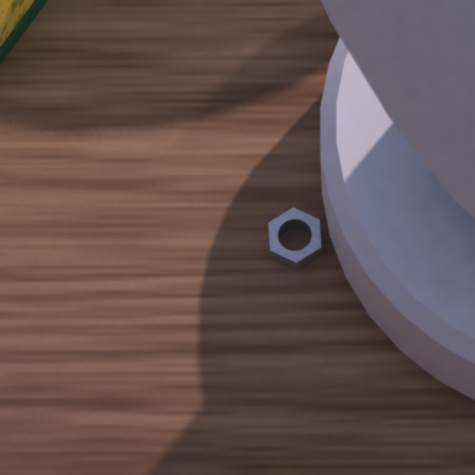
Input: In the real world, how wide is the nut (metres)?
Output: 0.013 meters
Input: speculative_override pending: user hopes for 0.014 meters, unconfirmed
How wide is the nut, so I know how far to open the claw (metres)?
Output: 0.013 meters
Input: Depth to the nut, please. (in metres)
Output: 0.471 meters
